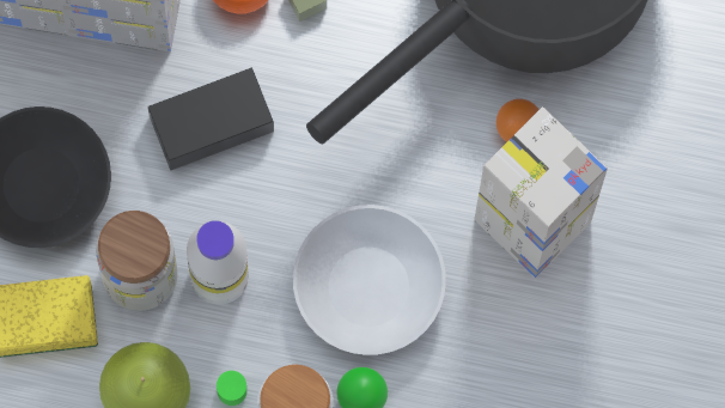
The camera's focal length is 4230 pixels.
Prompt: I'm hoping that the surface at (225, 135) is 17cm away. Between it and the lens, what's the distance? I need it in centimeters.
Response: 355cm

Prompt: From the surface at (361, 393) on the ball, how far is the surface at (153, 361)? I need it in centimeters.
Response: 17cm

